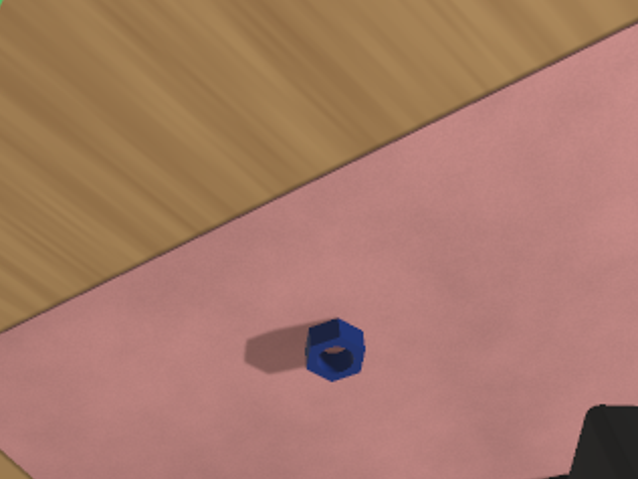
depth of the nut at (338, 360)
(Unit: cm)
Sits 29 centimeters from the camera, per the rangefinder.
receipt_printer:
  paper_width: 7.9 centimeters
29
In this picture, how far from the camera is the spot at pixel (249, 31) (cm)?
23
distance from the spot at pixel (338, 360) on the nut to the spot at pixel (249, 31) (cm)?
10.6
